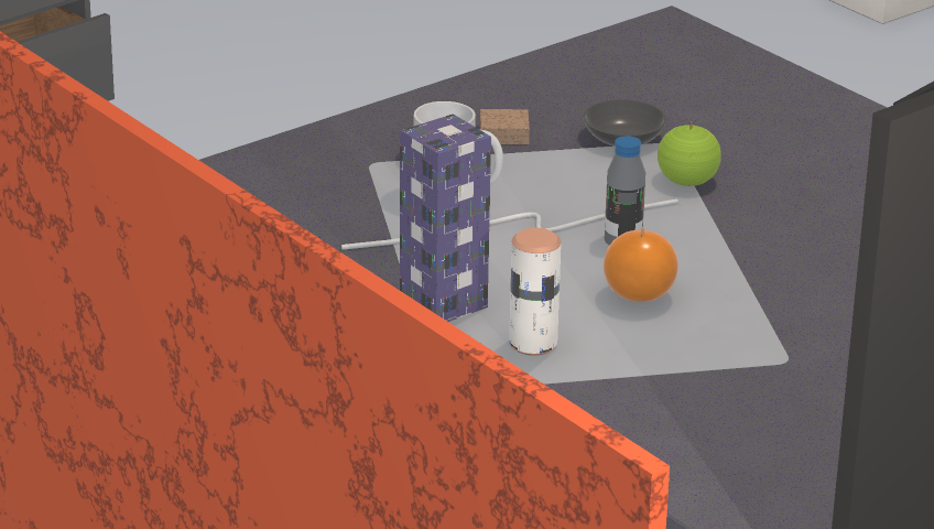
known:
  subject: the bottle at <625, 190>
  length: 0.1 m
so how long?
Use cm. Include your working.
Actual size = 10.0 cm (from the question)
No estimate is needed, so the answer is 10.0 cm.
